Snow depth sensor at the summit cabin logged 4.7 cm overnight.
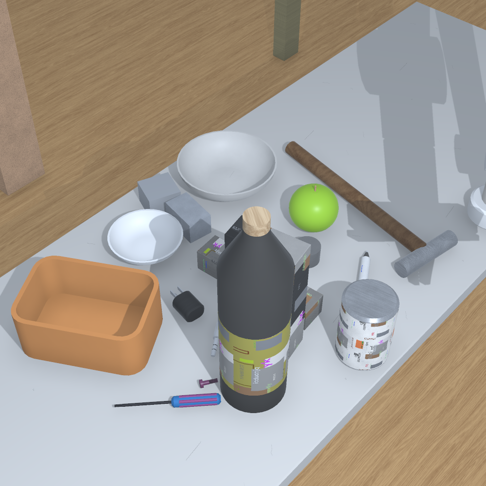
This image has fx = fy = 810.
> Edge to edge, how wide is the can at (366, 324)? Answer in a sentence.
That'd be about 7.2 cm.
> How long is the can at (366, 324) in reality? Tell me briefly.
12.6 cm end to end.
